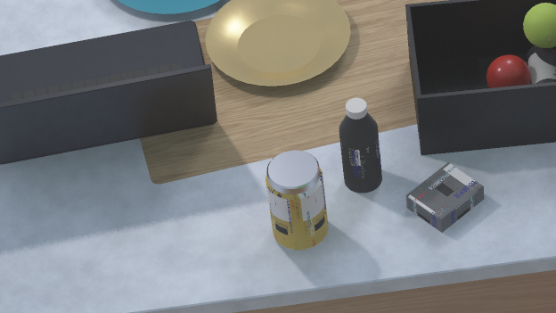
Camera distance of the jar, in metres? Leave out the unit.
3.22
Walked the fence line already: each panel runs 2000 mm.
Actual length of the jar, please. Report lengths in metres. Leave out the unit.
0.15
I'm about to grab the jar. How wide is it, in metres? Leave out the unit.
0.08
